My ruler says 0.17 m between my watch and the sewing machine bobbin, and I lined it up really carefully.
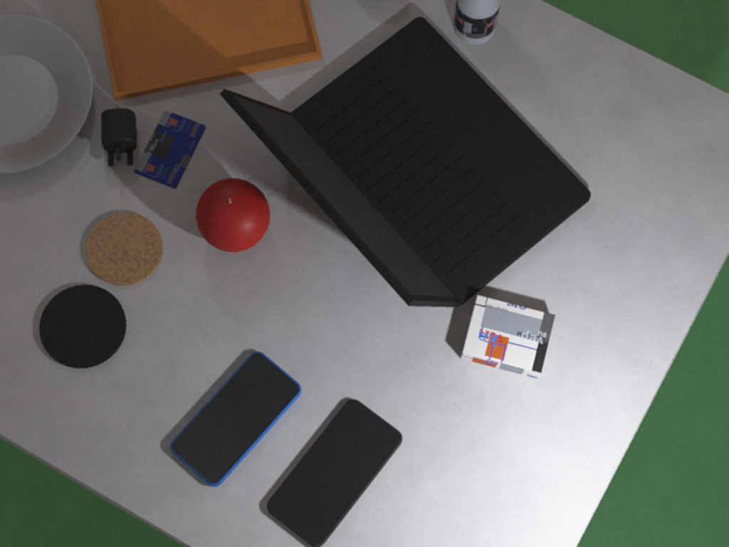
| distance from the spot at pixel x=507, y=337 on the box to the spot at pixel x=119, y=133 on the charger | 0.5 m |
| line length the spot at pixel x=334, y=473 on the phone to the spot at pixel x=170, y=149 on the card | 0.43 m |
